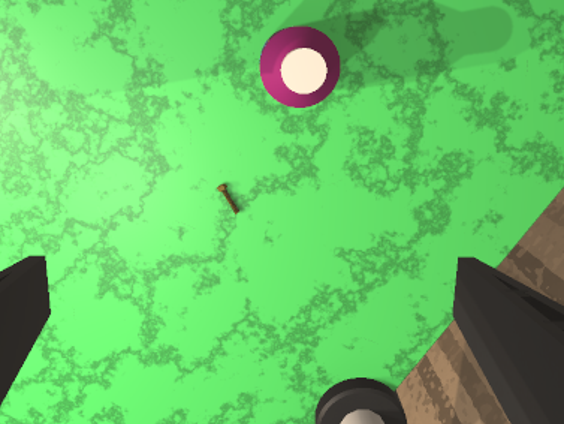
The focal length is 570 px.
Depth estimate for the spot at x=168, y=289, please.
55.8 cm.
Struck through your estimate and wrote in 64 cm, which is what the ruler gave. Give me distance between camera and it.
I'll go with the given 64 cm.
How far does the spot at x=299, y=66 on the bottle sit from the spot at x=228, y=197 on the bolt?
I get 20.9 cm.
